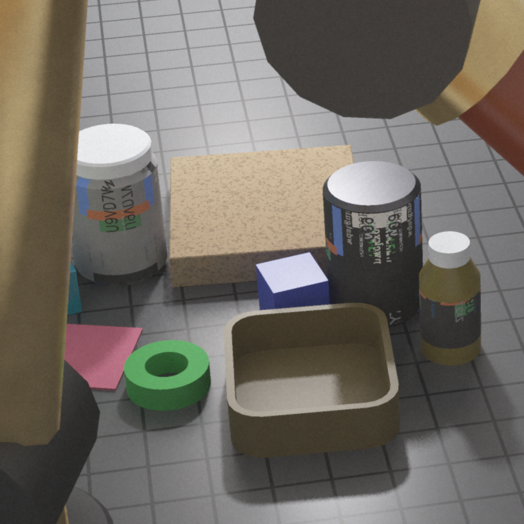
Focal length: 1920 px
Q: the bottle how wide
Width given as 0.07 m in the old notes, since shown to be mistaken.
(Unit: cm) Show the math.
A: Distance ≈ 140.8 cm
Endpoints: (419, 298), (480, 298)
Apparent size = 480 − 419 = 61 px
Actual size = distance × apparent size ÷ focal length = 140.8 × 61 ÷ 1920 = 4.5 cm
